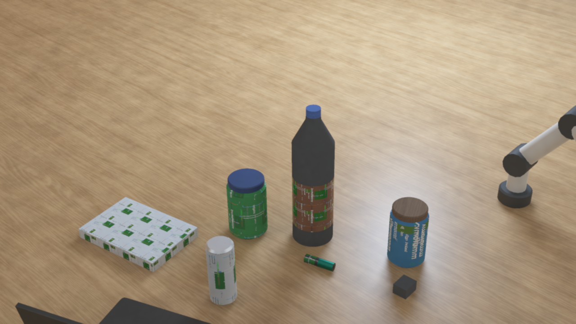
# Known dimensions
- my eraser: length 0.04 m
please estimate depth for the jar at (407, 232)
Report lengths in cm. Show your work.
Actual size ≈ 14.4 cm
Endpoints: (405, 267), (410, 197)
Size in pixels = sqrt((410 - 405)^2 + (267 - 197)^2) = 70 px
Focal length ≈ 750 px
Distance = focal length * actual size / size in pixels = 750 * 14.4 / 70 = 154.3 cm
